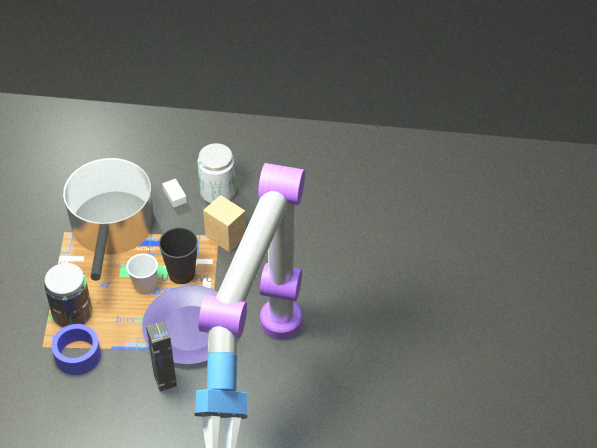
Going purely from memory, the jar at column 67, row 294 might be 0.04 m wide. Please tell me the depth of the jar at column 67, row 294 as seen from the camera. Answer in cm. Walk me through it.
Physical size ≈ 8.7 cm
Edge pixels: (48, 299), (88, 289)
Size in the image = sqrt((88 - 48)^2 + (299 - 289)^2) = 41 px
Focal length ≈ 1180 px
Depth = focal length * physical size / size in the image = 1180 * 8.7 / 41 = 250.4 cm
